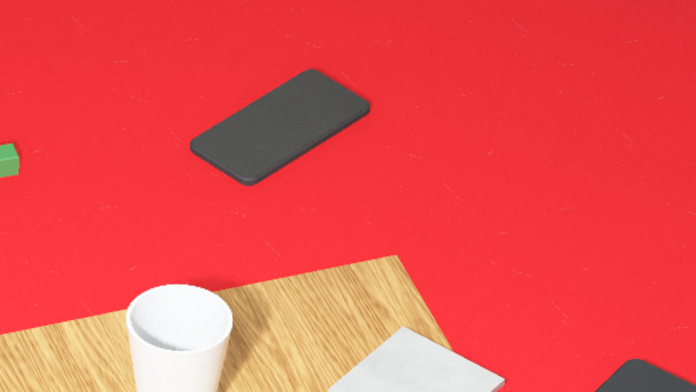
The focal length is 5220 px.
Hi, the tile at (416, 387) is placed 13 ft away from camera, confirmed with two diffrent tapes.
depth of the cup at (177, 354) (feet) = 12.6
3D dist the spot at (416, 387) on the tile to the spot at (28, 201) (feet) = 1.2
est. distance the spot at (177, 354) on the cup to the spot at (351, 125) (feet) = 1.4
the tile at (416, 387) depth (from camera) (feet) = 13
